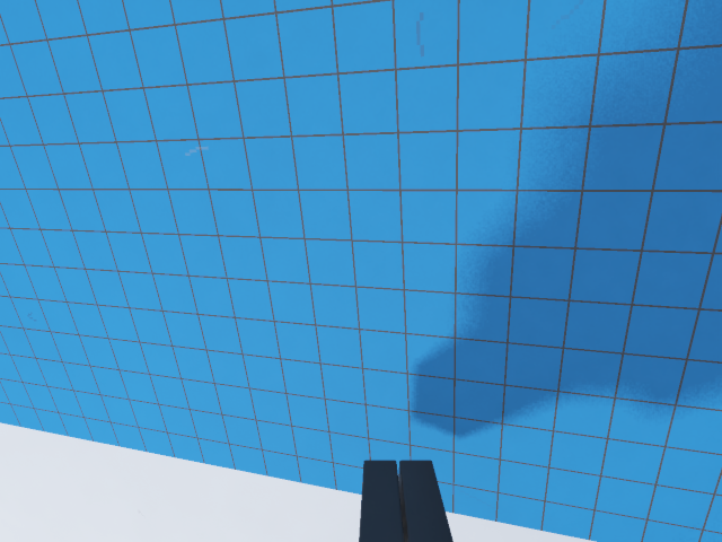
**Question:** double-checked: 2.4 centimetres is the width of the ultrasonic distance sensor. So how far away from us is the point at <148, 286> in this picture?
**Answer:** The point at <148, 286> sits 13 centimetres from the camera.

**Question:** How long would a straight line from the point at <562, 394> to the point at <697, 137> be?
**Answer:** A string stretched from the point at <562, 394> to the point at <697, 137> would measure 5.9 centimetres.

